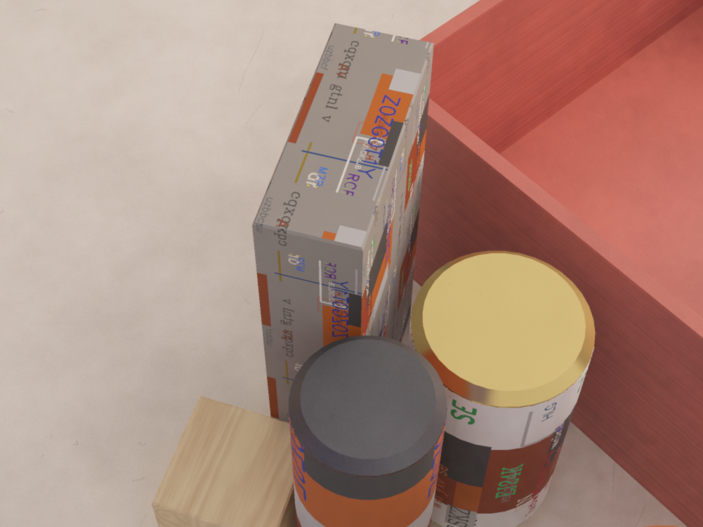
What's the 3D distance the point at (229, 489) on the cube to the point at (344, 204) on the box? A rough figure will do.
The segment joining the point at (229, 489) on the cube and the point at (344, 204) on the box has a length of 14cm.
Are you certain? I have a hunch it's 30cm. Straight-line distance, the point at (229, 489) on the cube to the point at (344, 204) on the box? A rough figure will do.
Straight-line distance, the point at (229, 489) on the cube to the point at (344, 204) on the box: 14cm.
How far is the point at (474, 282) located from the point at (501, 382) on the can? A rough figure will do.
A string stretched from the point at (501, 382) on the can to the point at (474, 282) would measure 4cm.
